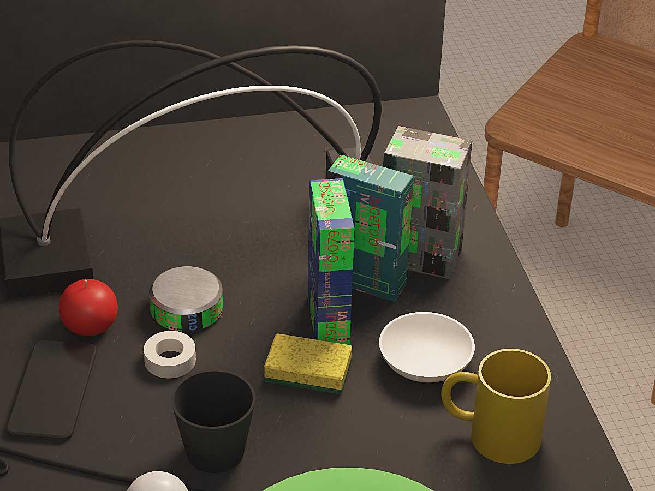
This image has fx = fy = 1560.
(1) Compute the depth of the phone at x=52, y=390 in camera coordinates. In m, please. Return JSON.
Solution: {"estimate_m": 1.71}
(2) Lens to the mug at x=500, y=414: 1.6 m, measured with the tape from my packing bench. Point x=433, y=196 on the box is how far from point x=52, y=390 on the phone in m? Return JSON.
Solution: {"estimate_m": 0.49}
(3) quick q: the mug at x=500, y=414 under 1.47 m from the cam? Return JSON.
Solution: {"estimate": false}
